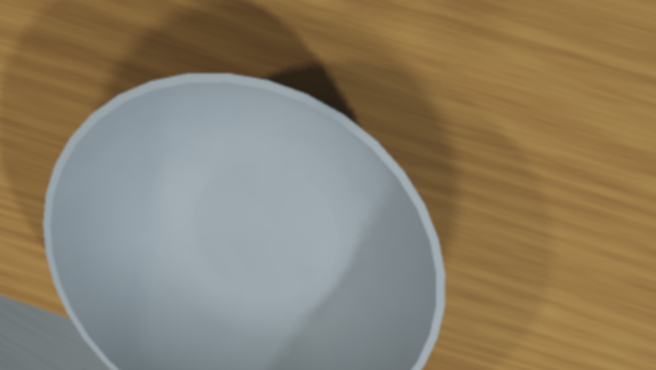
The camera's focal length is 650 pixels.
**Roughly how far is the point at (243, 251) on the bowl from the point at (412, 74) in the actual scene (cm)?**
11.1

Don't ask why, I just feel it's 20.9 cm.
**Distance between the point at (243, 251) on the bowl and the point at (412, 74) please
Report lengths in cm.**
11.1

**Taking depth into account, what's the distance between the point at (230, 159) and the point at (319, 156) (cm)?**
4

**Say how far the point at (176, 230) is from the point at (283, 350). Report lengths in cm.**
7.5

